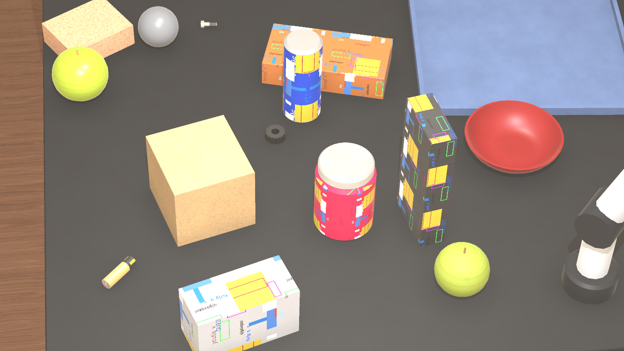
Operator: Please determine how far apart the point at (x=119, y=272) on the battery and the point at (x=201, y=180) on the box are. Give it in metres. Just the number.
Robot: 0.16
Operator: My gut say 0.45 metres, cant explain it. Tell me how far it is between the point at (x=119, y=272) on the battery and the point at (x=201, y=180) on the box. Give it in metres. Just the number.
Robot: 0.16
